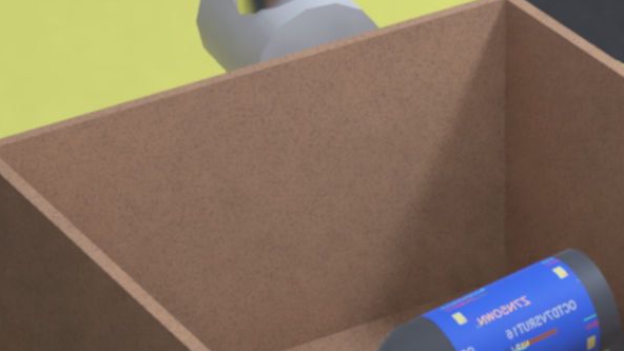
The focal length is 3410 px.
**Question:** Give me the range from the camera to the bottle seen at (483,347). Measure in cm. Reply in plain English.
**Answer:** 205 centimeters, roughly.

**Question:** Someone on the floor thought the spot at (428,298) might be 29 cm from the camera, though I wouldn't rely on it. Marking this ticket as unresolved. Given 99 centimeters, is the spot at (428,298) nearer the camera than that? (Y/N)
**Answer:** N.

